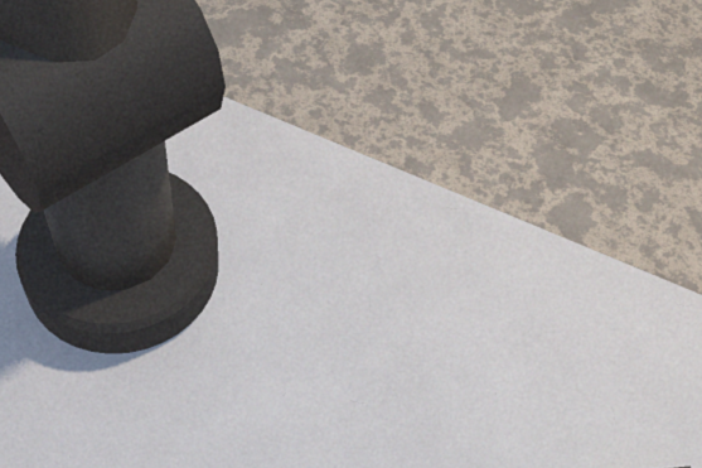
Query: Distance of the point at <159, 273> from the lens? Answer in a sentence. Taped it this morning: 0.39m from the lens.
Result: The z-distance from the camera to the point at <159, 273> is 0.39m.
